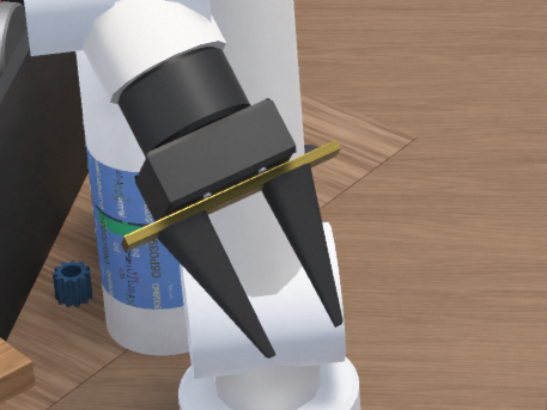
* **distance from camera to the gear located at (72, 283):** 2.83 m
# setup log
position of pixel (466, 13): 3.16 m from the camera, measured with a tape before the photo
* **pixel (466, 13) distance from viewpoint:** 3.16 m
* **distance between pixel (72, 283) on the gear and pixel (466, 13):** 0.47 m
